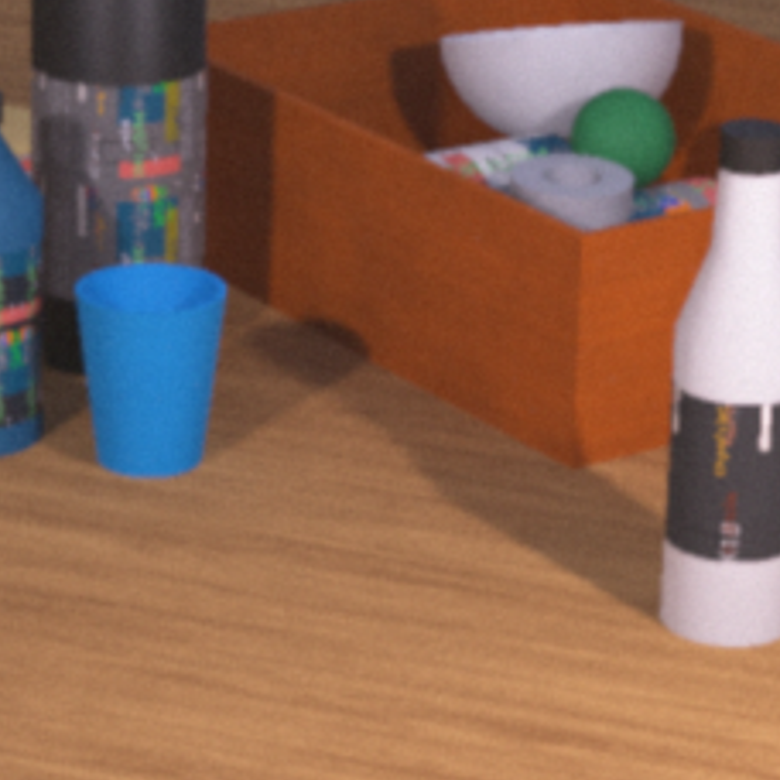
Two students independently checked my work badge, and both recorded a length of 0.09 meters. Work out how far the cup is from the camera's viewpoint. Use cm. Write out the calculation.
True size ≈ 10.6 cm
Endpoints: (150, 265), (150, 477)
Size in pixels = 477 - 265 = 212 px
Focal length ≈ 4040 px
Depth = focal length · true size / size in pixels = 4040 · 10.6 / 212 = 202.0 cm
